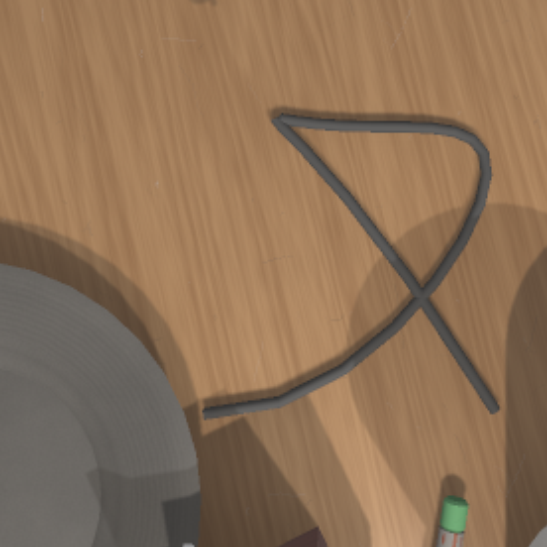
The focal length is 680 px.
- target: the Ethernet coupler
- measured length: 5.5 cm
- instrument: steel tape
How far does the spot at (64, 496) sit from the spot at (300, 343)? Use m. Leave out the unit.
0.089
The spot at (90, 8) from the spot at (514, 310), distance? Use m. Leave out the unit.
0.179
